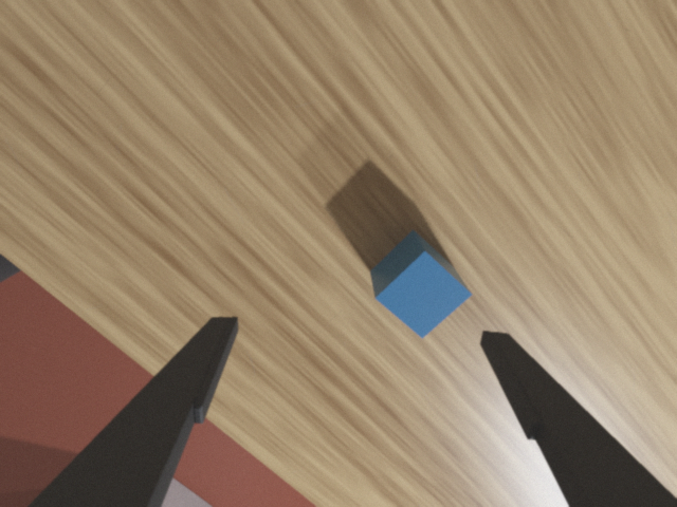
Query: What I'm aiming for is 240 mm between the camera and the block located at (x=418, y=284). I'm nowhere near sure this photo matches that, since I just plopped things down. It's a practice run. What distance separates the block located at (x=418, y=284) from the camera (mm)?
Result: 213
